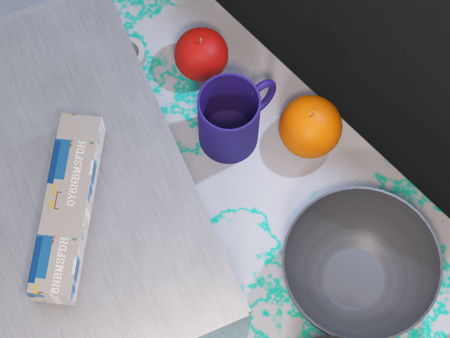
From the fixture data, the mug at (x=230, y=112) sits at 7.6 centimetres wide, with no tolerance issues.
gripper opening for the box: 4.7 centimetres
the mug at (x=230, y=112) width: 7.6 centimetres
